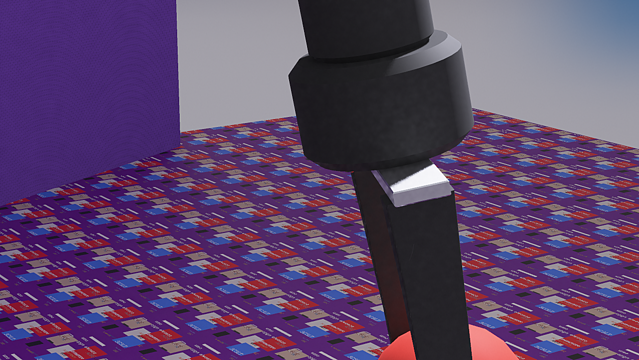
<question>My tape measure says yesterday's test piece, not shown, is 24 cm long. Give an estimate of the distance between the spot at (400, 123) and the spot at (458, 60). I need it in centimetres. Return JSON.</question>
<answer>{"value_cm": 3.8}</answer>
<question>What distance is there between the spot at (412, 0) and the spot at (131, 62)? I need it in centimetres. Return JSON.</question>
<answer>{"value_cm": 511.4}</answer>
